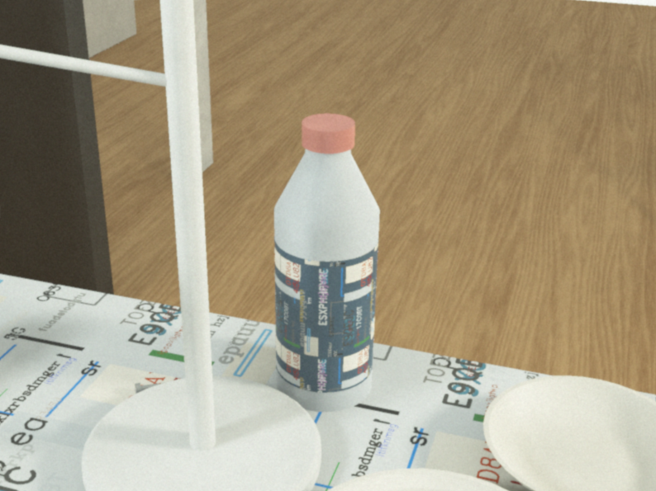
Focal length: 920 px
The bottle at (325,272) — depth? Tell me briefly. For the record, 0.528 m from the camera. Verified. You said it's 0.528 m.
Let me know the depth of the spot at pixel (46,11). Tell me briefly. It's 1.494 m away.
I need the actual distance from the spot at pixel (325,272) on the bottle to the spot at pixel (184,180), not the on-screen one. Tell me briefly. 0.119 m
